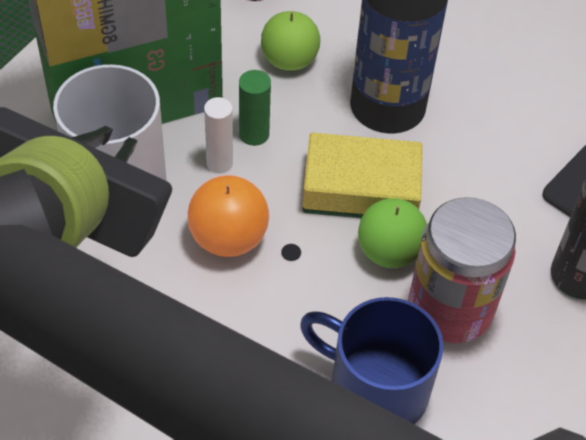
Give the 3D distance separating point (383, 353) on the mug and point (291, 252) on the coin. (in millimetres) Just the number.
128
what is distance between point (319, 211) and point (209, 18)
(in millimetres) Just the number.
200
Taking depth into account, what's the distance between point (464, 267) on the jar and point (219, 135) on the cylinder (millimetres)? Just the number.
271
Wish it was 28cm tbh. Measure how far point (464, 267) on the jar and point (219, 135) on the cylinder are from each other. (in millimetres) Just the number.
271
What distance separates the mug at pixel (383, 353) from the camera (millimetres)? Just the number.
953
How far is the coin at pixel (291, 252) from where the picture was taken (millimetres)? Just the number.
1012
